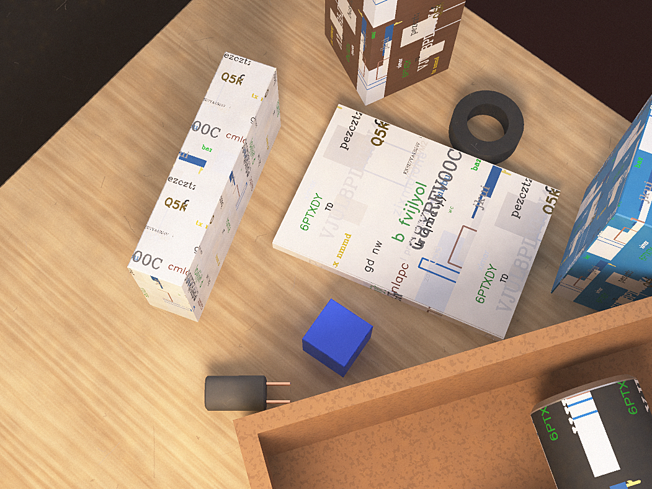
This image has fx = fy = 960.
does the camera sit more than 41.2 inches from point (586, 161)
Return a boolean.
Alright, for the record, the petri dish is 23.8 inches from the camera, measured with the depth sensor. False.
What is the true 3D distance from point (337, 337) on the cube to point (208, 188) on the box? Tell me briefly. Just about 5.3 inches.
